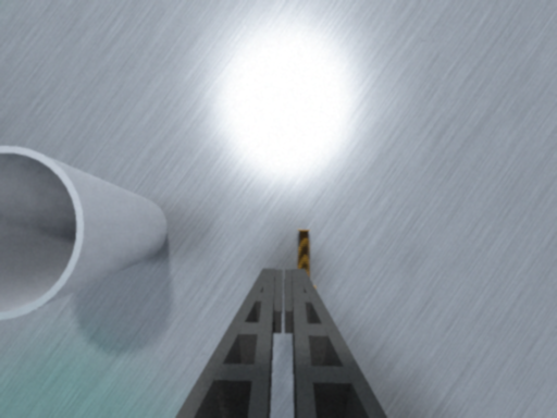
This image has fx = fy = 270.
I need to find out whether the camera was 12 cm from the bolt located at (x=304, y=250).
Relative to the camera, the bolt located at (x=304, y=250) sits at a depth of 19.2 cm.
